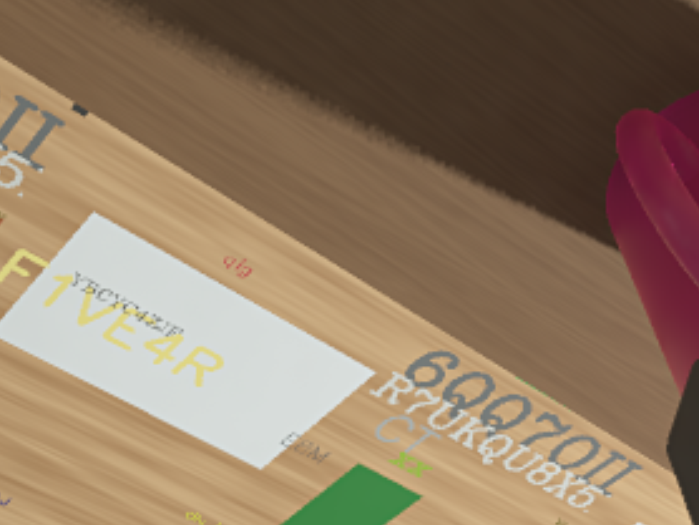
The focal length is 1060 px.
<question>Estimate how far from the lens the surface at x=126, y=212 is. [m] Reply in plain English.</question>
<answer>The surface at x=126, y=212 is at a depth of 0.319 m.</answer>
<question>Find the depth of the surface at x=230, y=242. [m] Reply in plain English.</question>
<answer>Relative to the camera, the surface at x=230, y=242 sits at a depth of 0.329 m.</answer>
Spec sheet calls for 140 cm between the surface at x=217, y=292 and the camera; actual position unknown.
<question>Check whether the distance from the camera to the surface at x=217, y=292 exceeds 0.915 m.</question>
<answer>no</answer>
